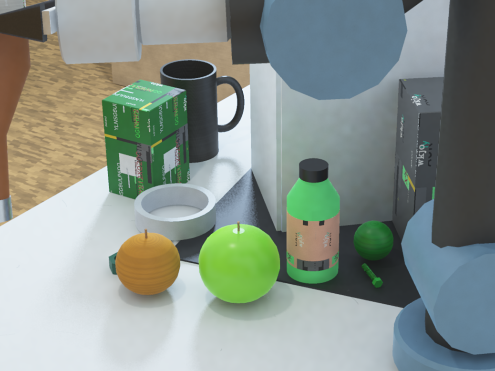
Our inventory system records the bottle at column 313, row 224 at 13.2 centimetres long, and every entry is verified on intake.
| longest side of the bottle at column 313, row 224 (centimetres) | 13.2 |
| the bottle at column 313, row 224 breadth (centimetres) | 5.4 |
